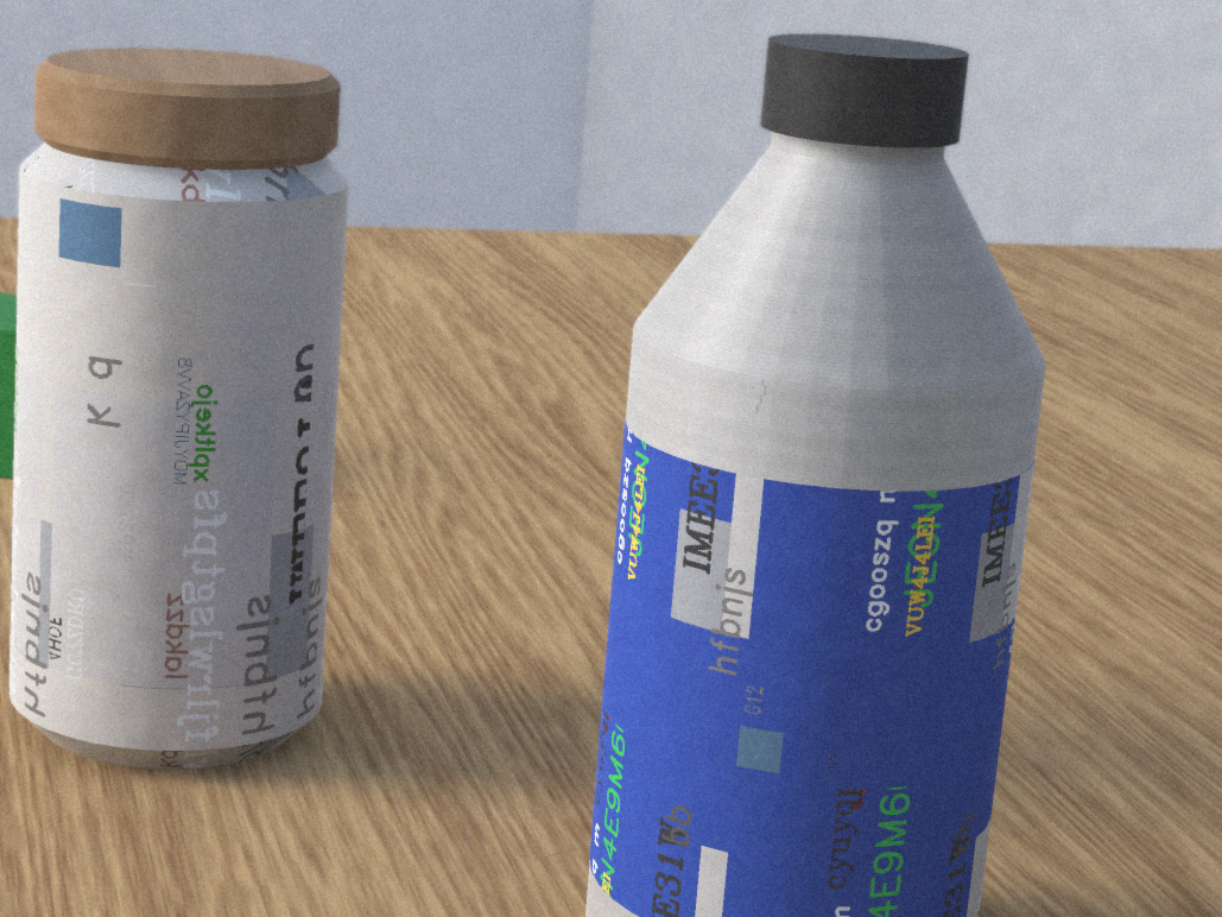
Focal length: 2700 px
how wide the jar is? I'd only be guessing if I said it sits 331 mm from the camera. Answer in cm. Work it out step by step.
Depth ~ 50.2 cm
Edges: (16, 400), (335, 417)
Apparent size = sqrt((335 - 16)**2 + (417 - 400)**2) = 319 px
True size = depth * apparent size / focal length = 50.2 * 319 / 2700 = 5.9 cm
